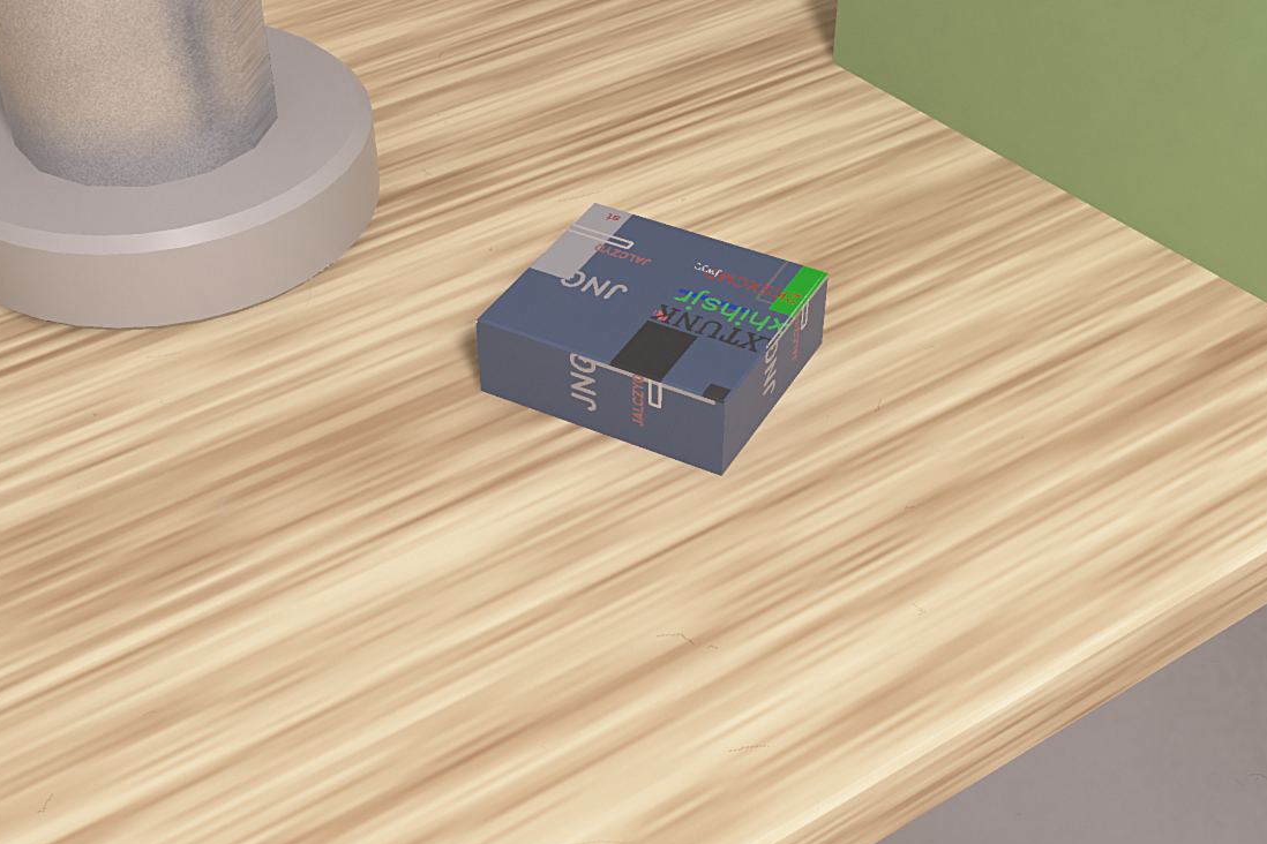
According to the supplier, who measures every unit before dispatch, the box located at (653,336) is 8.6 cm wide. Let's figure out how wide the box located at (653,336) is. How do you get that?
Actual span ≈ 8.6 cm (your figure)
There's nothing to calculate: the width is 8.6 cm.
